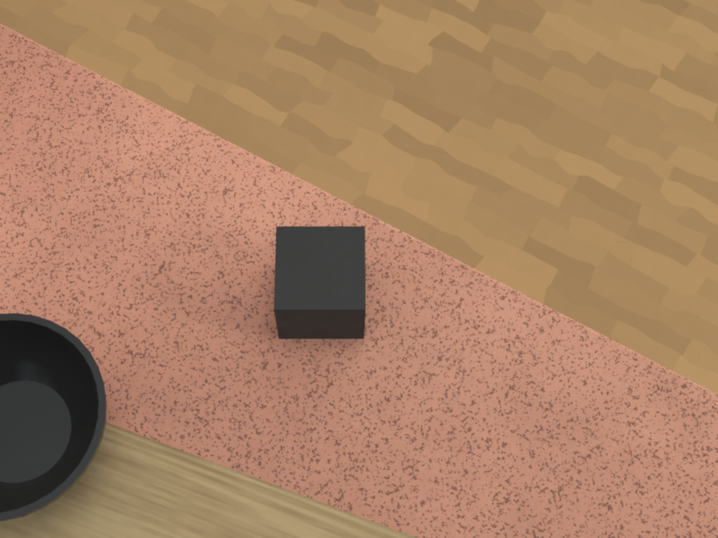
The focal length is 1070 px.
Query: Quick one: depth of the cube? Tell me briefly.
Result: Roughly 44.2 centimeters from the viewpoint.
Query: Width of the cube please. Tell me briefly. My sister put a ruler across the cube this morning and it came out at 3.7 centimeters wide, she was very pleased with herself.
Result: 3.7 centimeters
